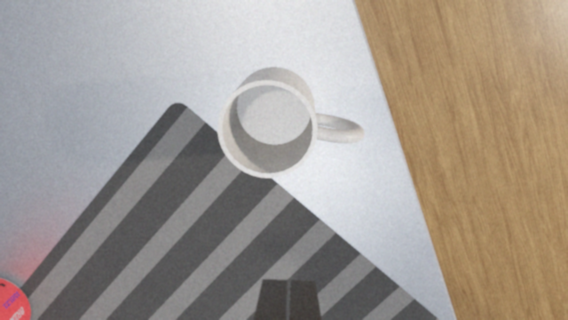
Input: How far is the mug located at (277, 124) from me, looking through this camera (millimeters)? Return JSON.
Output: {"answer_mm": 390}
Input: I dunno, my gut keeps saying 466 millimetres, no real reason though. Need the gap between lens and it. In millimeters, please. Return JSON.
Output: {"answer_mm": 390}
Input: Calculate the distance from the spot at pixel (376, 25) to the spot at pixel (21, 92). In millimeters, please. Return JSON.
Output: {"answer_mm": 913}
